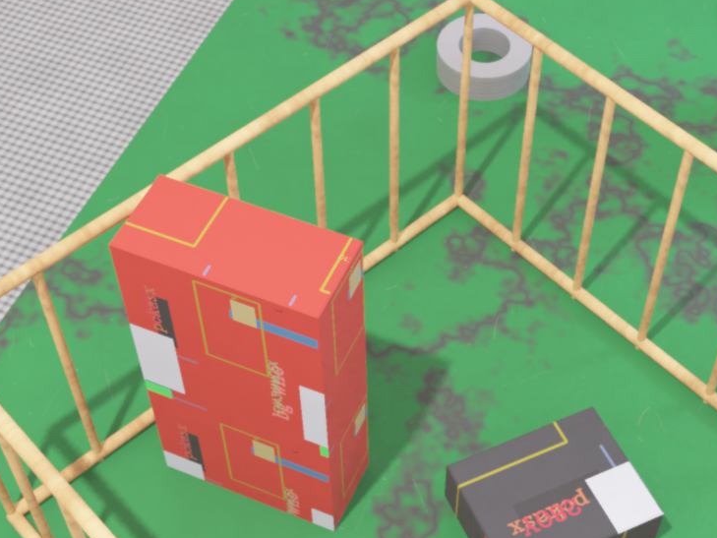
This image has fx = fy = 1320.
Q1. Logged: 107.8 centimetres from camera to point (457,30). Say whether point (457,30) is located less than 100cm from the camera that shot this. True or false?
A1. false

